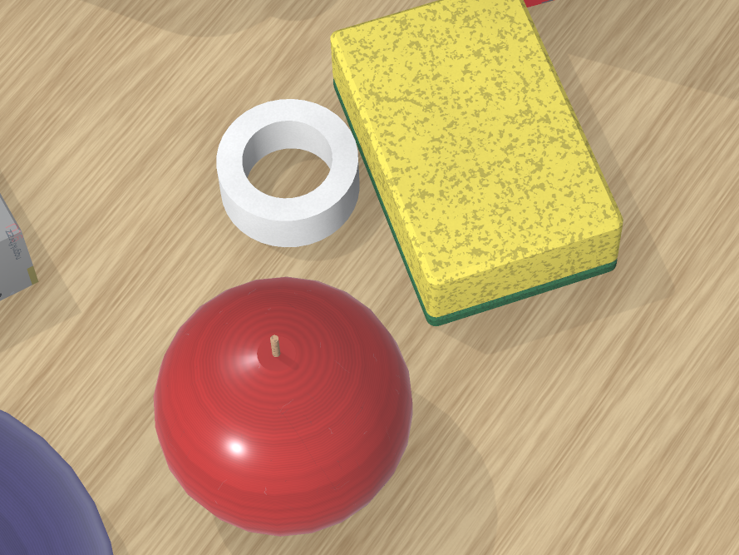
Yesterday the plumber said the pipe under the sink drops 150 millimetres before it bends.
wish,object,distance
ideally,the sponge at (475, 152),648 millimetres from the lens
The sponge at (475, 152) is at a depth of 763 millimetres.
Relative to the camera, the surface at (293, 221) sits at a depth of 770 millimetres.
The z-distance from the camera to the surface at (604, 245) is 758 millimetres.
